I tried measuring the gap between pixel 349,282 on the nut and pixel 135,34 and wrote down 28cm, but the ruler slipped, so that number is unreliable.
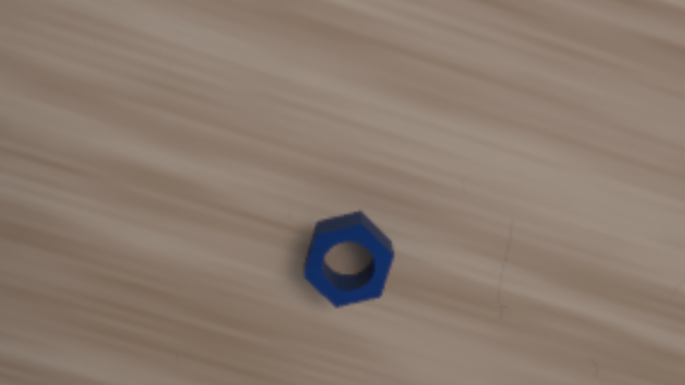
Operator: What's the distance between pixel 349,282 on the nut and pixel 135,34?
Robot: Approximately 7.7cm
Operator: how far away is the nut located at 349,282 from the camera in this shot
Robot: Approximately 22.8cm
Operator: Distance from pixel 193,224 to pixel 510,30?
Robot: Approximately 8.9cm
